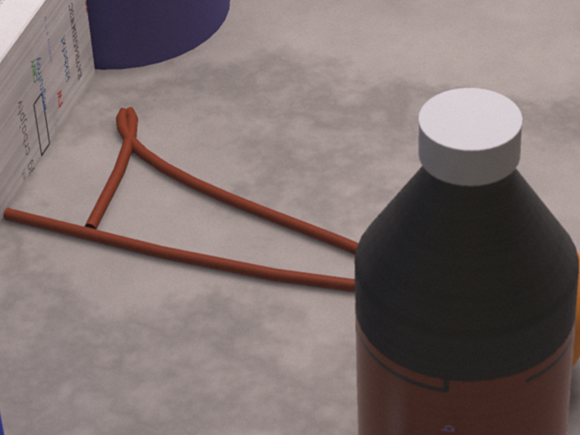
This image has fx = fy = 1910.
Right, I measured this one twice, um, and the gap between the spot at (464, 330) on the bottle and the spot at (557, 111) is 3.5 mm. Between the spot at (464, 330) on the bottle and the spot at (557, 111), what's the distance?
It looks closer to 310 mm, so I'd double-check that 3.5 mm.
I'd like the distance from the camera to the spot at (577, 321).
688 mm
